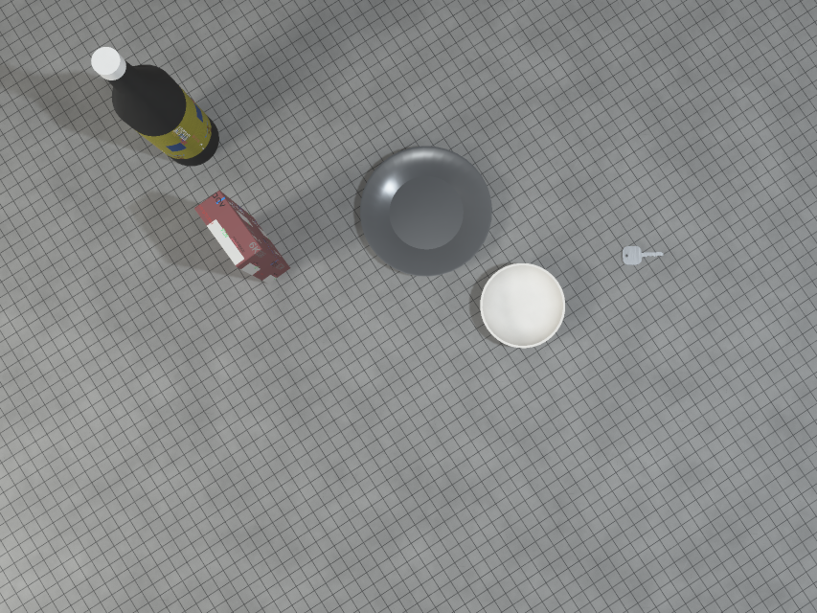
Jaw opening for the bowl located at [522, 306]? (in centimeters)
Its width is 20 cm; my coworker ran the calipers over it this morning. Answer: 20 cm.
